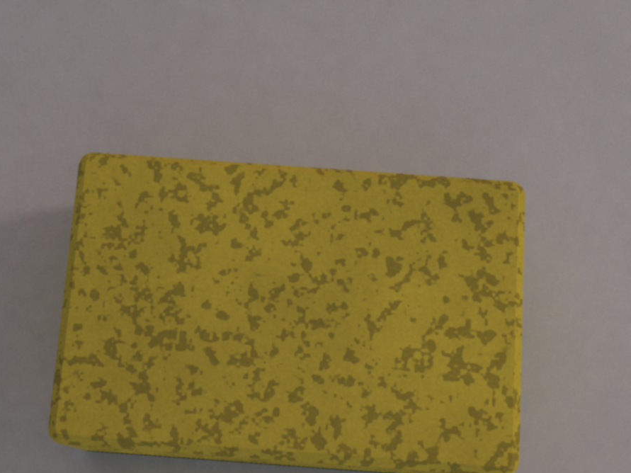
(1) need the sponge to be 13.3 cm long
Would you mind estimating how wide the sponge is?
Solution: Approx. 6.8 cm
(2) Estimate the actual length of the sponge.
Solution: Approx. 10.3 cm
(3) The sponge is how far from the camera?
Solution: Approx. 23.5 cm
